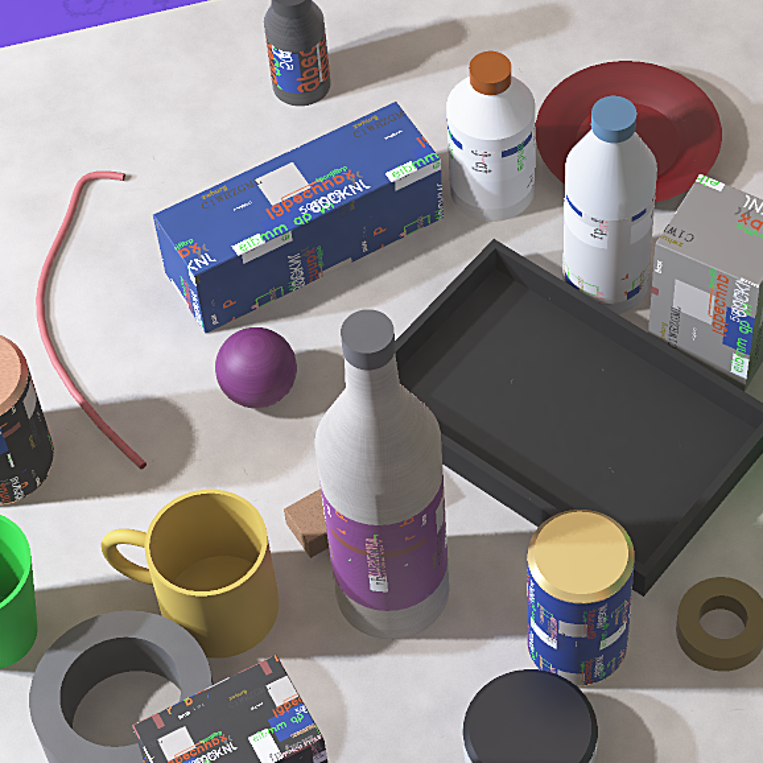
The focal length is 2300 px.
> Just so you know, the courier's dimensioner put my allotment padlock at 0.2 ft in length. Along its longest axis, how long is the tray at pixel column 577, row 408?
0.8 ft
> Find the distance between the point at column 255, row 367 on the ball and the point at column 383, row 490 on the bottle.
0.8 ft
